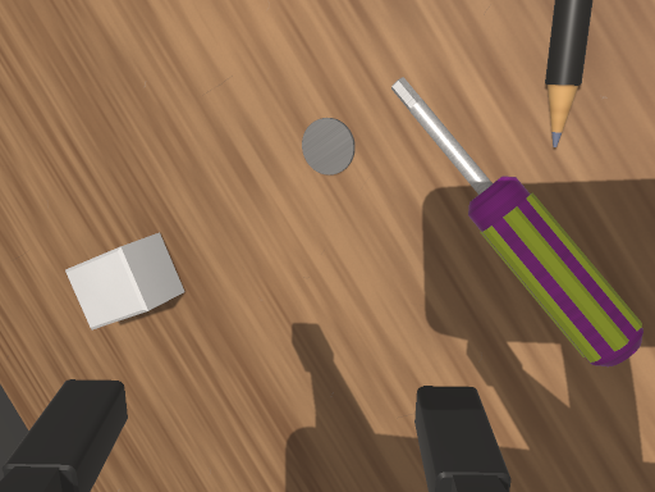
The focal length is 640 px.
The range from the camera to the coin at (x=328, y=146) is 24 centimetres.
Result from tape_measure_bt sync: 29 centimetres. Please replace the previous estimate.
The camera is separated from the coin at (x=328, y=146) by 29 centimetres.
